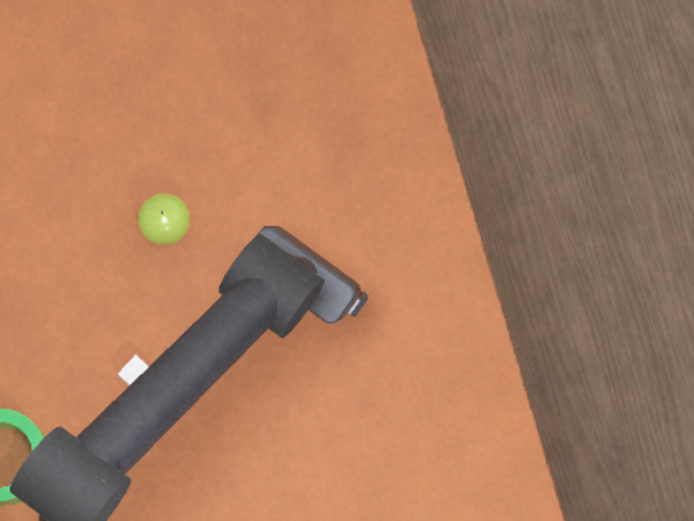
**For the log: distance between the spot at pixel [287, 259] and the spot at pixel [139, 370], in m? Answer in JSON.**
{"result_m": 0.46}

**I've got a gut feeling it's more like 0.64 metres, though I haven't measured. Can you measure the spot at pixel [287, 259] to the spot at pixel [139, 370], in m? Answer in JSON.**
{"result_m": 0.46}

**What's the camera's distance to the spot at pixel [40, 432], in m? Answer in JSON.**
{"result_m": 2.28}

